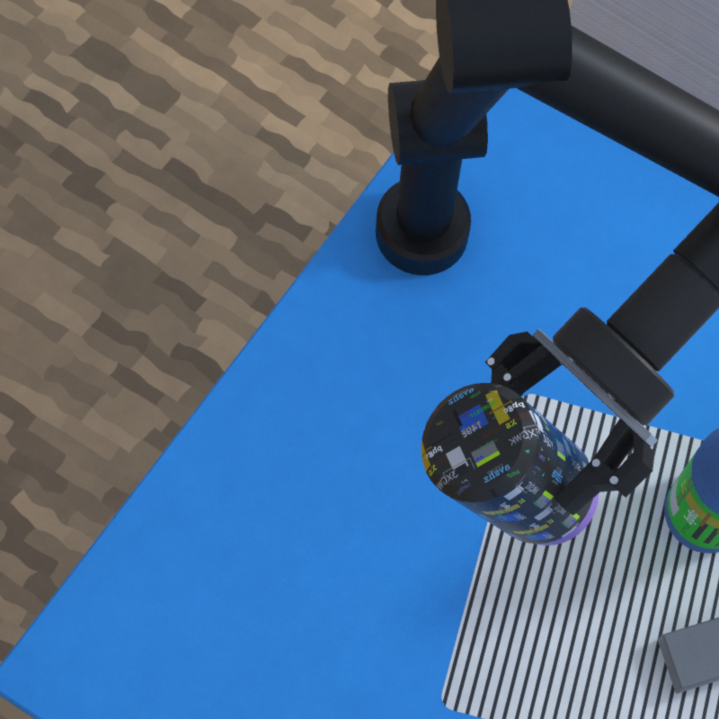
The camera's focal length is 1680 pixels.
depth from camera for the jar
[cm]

91.1

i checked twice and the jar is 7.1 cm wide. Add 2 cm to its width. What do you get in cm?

9.1

